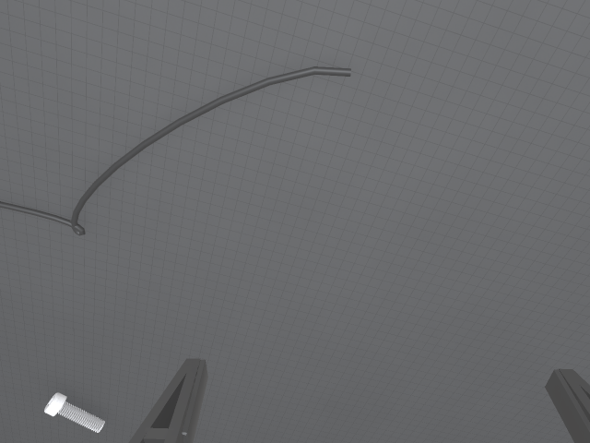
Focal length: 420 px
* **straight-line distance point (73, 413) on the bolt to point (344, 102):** 37 centimetres
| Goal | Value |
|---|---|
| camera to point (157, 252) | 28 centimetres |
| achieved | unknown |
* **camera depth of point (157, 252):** 30 centimetres
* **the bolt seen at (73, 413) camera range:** 39 centimetres
